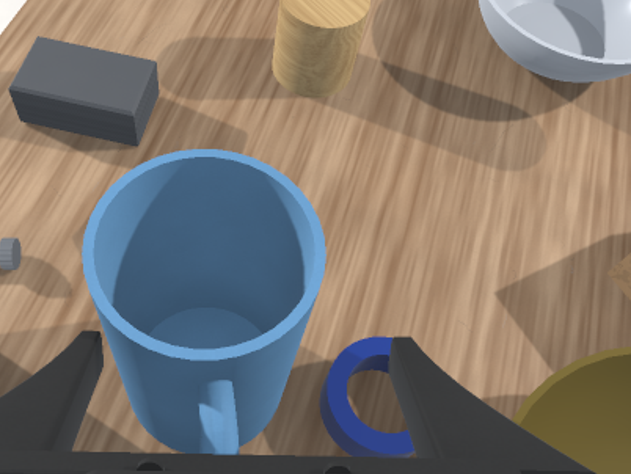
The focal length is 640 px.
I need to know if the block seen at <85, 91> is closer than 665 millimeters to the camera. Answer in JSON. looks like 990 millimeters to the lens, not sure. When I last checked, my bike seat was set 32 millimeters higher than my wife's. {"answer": true}
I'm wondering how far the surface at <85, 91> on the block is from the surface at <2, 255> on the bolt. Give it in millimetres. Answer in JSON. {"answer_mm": 90}
